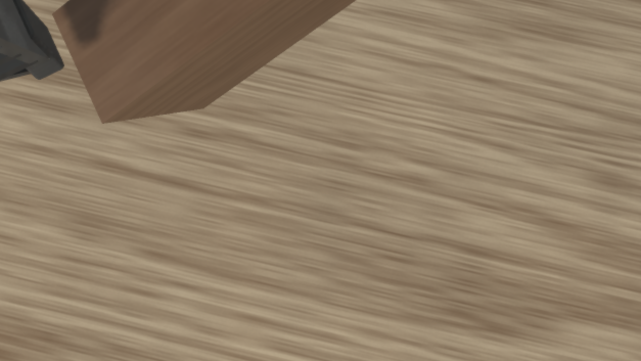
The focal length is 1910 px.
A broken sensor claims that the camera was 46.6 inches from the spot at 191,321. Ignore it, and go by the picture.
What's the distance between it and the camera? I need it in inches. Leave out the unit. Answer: 22.2
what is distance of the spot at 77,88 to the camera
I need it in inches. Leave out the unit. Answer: 23.9
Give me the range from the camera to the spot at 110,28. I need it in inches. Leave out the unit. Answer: 12.6
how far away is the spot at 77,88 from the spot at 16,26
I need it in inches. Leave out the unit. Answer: 13.1
